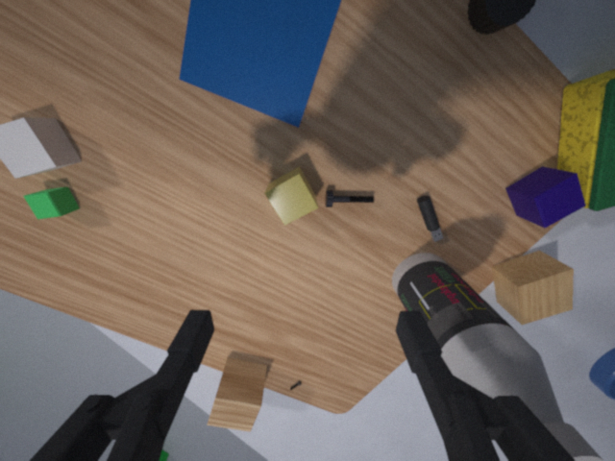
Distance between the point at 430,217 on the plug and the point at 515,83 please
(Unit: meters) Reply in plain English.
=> The segment joining the point at 430,217 on the plug and the point at 515,83 has a length of 0.113 meters.
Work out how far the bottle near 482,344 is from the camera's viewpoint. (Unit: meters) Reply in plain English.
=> The camera is separated from the bottle near 482,344 by 0.146 meters.
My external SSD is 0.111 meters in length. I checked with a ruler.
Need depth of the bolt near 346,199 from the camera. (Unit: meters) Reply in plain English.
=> The z-distance from the camera to the bolt near 346,199 is 0.205 meters.
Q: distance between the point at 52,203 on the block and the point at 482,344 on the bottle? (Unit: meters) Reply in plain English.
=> In the real scene, the point at 52,203 on the block and the point at 482,344 on the bottle are separated by 0.314 meters, point to point.
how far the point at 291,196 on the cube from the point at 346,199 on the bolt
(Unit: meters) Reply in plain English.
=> Measured in 3D, the distance from the point at 291,196 on the cube to the point at 346,199 on the bolt is 0.049 meters.
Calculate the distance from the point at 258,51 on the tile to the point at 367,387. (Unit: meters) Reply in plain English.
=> Taking depth into account, the point at 258,51 on the tile and the point at 367,387 are 0.373 meters apart.
